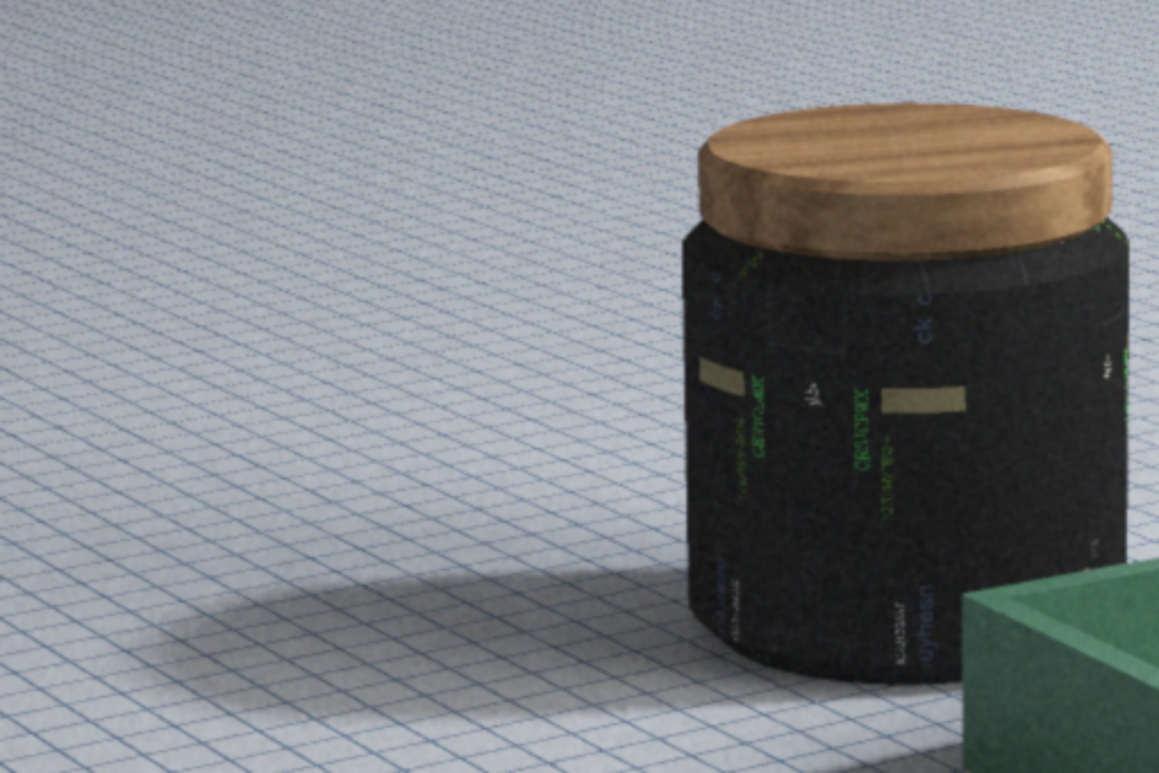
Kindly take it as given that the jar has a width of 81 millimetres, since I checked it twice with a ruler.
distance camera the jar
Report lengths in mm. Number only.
779
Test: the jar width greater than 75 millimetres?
Yep
